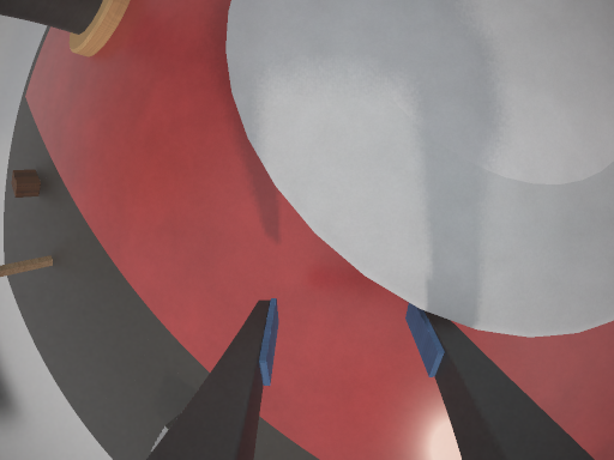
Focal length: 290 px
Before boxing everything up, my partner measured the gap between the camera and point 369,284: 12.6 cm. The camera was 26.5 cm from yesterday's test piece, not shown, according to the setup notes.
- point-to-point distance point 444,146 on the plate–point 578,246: 7.2 cm
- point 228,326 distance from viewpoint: 15.8 cm
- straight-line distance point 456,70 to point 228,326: 17.6 cm
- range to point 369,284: 12.6 cm
